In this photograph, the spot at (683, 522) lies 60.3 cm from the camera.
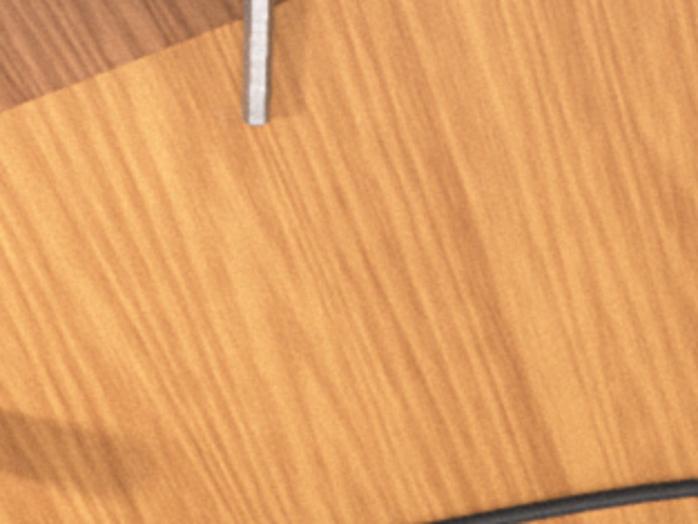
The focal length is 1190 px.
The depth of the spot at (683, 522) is 60.3 cm.
